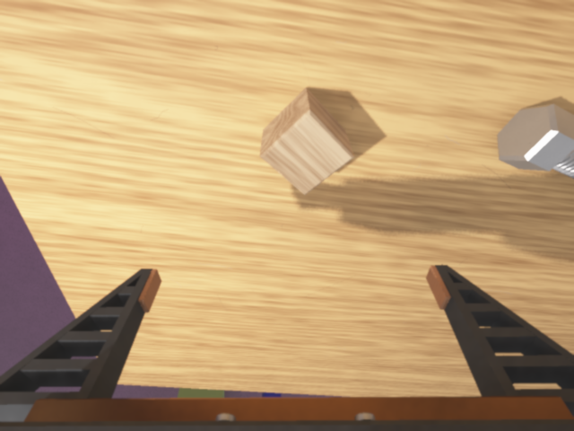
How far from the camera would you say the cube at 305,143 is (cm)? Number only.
15.4

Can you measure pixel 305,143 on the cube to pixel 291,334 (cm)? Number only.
24.9

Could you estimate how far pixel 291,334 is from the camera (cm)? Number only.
33.9

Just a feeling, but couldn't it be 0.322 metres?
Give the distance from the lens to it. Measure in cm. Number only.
33.9

